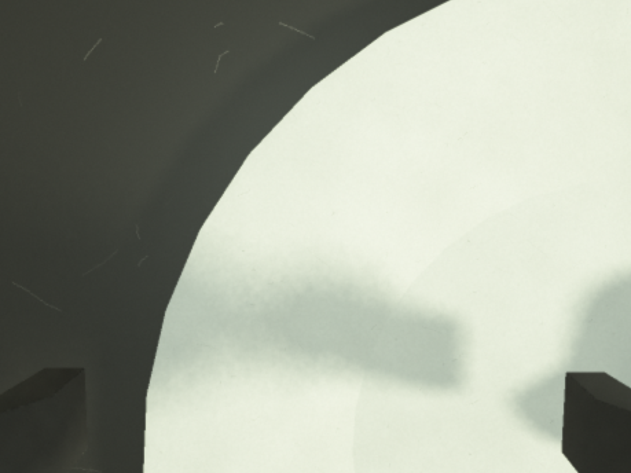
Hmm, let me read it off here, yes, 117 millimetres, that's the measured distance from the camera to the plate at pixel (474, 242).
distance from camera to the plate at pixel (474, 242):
117 millimetres
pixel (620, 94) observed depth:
110 millimetres
